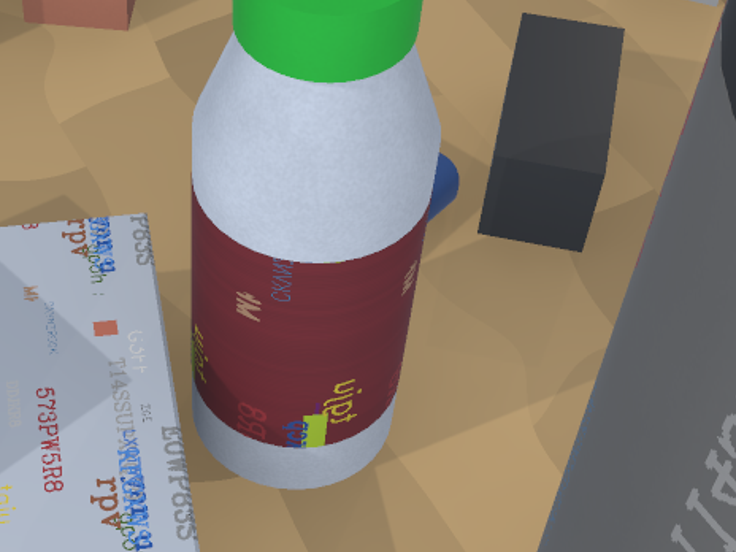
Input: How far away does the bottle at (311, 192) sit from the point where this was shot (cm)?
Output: 24.6 cm
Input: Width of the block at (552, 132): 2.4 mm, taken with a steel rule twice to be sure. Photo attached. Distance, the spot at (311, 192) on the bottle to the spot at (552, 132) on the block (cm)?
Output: 11.6 cm
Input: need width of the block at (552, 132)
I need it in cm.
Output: I think there's been a mix-up: it looks like 2.4 cm, not 2.4 mm.
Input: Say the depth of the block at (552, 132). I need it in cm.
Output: 34 cm
